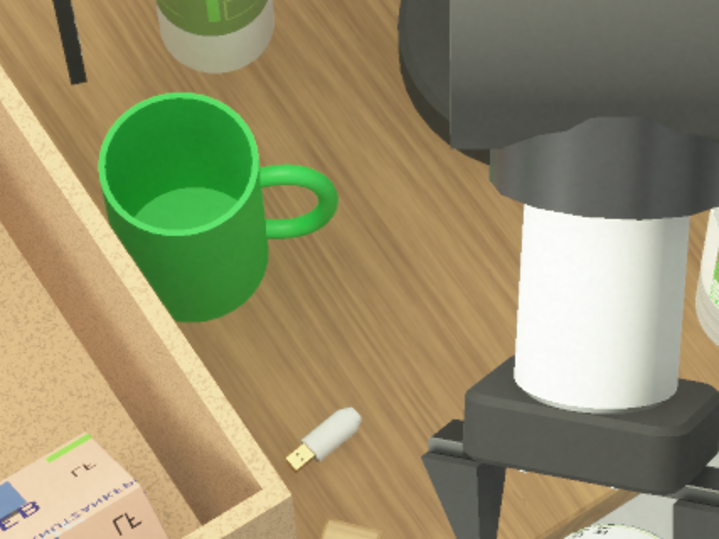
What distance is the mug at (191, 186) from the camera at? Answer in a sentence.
The mug at (191, 186) sits about 1673 millimetres away.
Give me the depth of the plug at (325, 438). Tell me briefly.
1608 millimetres from the camera.
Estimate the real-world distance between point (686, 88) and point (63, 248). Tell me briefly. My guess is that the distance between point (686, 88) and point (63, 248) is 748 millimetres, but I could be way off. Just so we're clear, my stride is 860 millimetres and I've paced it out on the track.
Straight line: 504 millimetres.
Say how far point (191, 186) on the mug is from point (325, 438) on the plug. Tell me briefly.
Estimated: 157 millimetres.
